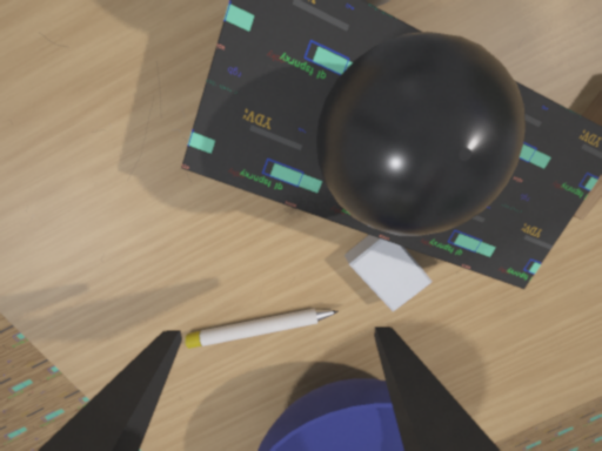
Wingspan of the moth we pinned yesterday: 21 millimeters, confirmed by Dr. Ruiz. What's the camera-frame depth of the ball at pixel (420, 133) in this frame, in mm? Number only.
86

